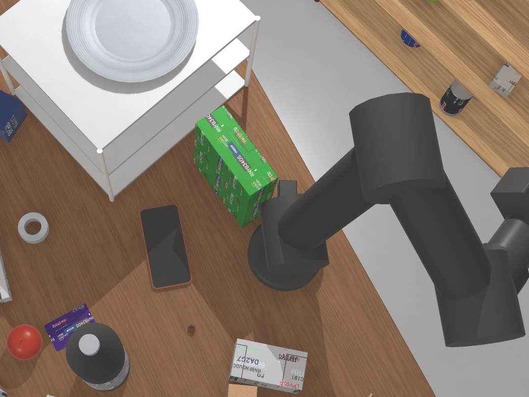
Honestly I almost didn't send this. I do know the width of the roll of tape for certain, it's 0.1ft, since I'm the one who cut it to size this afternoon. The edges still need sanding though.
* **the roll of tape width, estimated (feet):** 0.1
